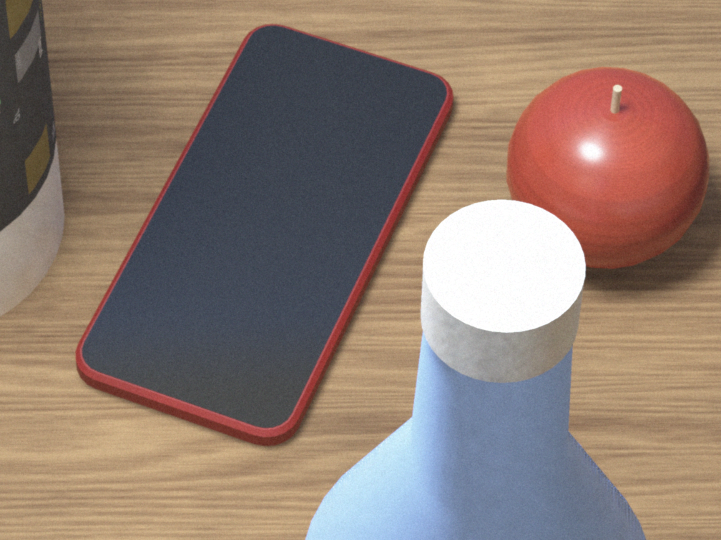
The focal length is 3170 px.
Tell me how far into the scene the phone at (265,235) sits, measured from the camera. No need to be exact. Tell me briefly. Around 95 centimeters.
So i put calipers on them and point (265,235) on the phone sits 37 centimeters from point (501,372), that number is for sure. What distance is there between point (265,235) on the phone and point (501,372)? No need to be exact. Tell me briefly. Straight line: 37 centimeters.
